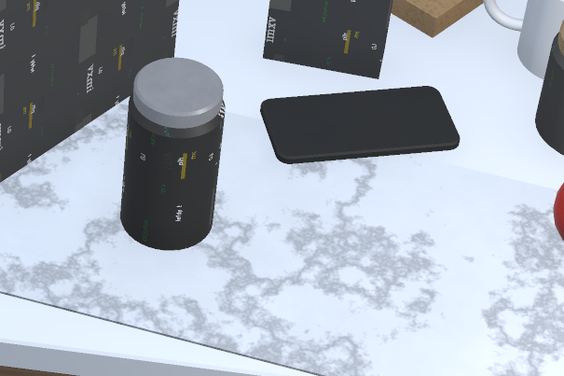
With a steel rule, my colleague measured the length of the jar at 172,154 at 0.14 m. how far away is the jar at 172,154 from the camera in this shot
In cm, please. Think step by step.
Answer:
Physical size = 14.0 cm (from the question)
Edges: (161, 249), (182, 57)
Size in pixels = sqrt((182 - 161)^2 + (249 - 57)^2) = 193 px
Focal length ≈ 2190 px
Distance = focal length * physical size / size in pixels = 2190 * 14.0 / 193 = 158.9 cm
